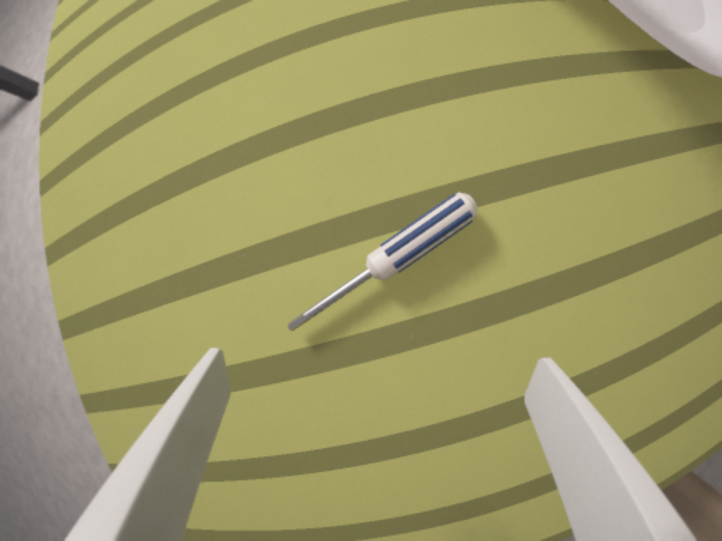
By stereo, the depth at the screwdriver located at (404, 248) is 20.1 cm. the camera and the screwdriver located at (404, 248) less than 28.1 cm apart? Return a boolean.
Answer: true
